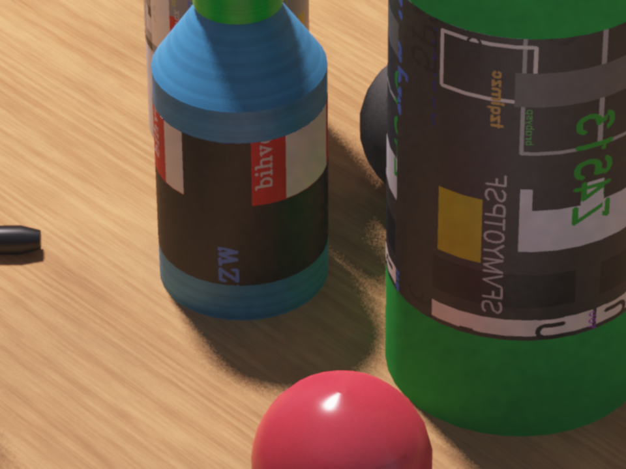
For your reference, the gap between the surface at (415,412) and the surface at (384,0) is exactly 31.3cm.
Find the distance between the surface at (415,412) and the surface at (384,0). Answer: 31.3cm
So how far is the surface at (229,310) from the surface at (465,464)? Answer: approximately 11cm
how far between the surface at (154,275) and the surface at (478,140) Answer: approximately 18cm
